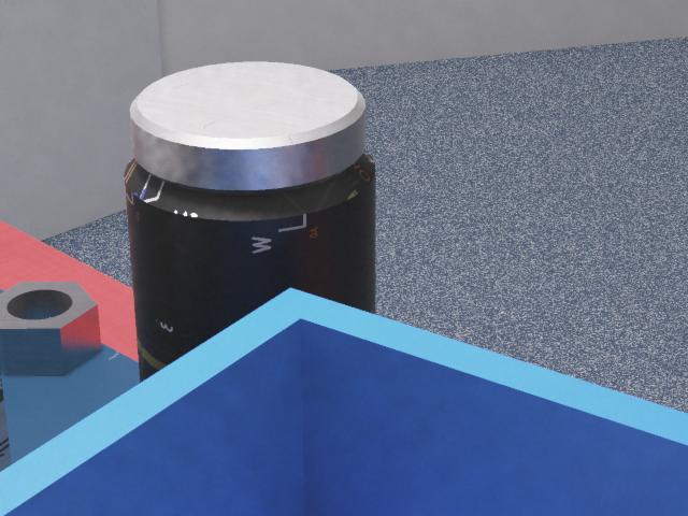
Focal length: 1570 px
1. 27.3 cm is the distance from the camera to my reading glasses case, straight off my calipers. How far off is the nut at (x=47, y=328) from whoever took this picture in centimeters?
48.5
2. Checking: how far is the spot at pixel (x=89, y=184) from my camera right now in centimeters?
281.5
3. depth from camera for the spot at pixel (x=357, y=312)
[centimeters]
36.9
